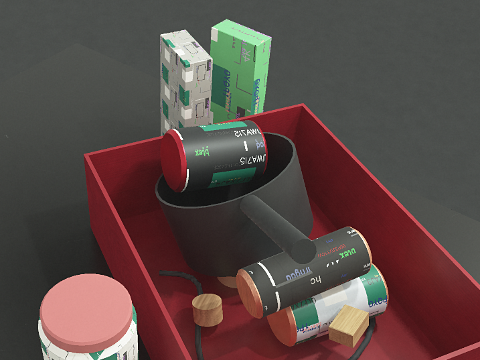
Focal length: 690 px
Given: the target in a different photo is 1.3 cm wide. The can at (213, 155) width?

7 cm

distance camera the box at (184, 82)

88 cm

